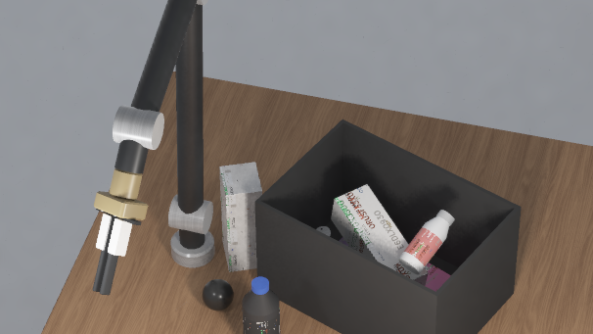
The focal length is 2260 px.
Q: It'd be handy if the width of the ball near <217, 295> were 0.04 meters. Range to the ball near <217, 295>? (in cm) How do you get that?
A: Actual span ≈ 5.5 cm
Edge pixels: (206, 305), (228, 283)
Apparent span = √((228 − 206)² + (305 − 283)²) = 31 px
Distance = focal length × actual span ÷ apparent span = 2260 × 5.5 ÷ 31 = 401.0 cm
